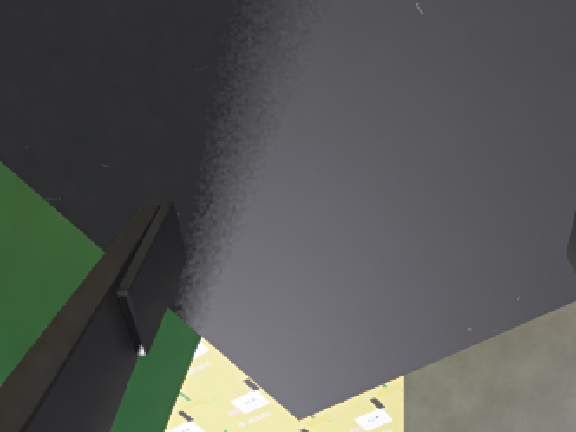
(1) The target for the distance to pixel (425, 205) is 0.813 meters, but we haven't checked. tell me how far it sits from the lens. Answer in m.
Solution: 0.395 meters.
